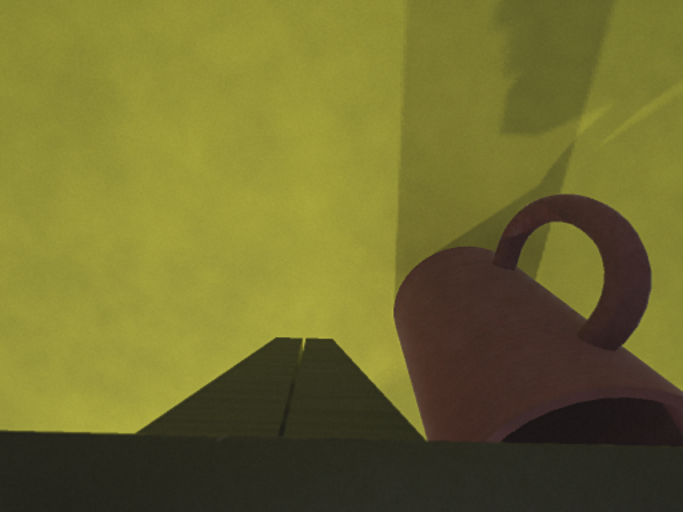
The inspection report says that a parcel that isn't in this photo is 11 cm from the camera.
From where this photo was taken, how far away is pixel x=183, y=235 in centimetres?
18.3 centimeters
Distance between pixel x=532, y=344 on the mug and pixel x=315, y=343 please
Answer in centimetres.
6.1 centimeters
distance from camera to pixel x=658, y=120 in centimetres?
16.6 centimeters
